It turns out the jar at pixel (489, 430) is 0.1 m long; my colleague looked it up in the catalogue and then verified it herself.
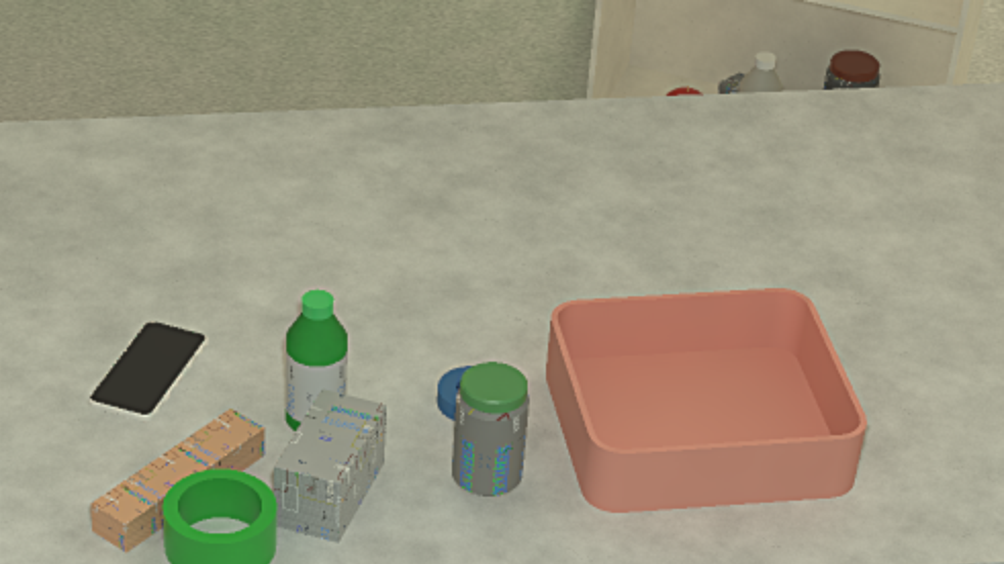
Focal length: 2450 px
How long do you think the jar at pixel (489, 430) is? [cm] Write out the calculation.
Real size ≈ 10.0 cm (from the question)
So the length is 10.0 cm.
